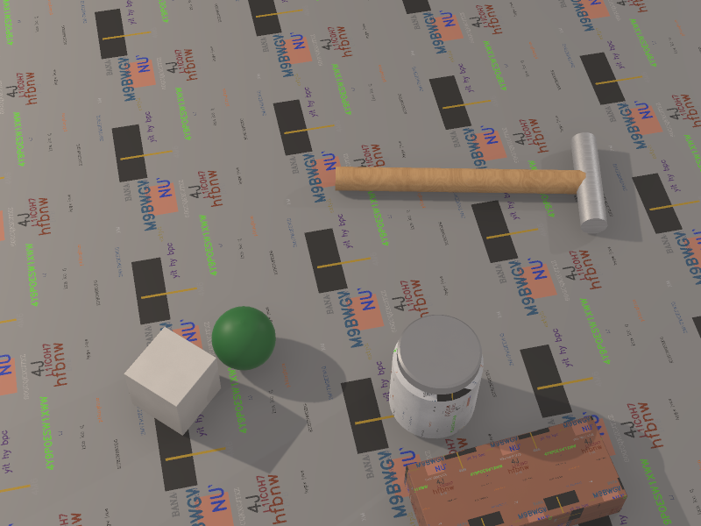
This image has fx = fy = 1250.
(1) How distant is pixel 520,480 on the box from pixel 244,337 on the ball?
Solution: In the real scene, pixel 244,337 on the ball and pixel 520,480 on the box are separated by 10.8 inches, point to point.
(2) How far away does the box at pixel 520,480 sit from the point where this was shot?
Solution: The distance between the lens and the box at pixel 520,480 is 42.1 inches.
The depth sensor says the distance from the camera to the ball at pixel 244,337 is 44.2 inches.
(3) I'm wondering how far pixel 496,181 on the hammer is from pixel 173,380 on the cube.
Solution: As the crow flies, pixel 173,380 on the cube to pixel 496,181 on the hammer is 15.6 inches.
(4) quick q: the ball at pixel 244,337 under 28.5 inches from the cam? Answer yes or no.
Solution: no
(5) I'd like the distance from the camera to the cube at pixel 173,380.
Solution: The distance from the camera to the cube at pixel 173,380 is 43.1 inches.
